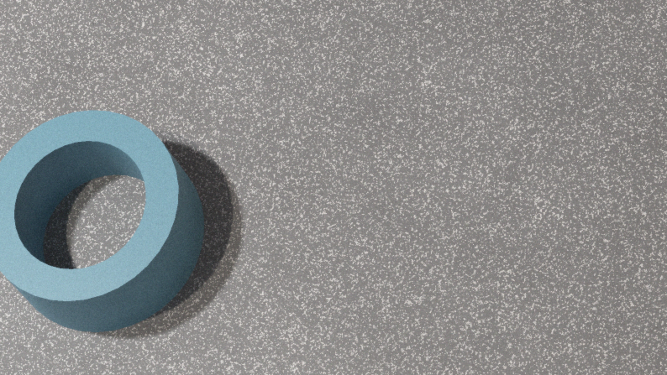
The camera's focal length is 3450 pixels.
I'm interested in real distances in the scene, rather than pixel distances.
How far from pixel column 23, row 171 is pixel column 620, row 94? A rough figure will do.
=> Looks like 0.3 m.
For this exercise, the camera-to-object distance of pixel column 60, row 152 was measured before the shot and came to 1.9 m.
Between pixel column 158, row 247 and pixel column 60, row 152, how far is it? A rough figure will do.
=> It comes to 0.1 m.
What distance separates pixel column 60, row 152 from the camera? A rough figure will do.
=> Depth: 1.9 m.
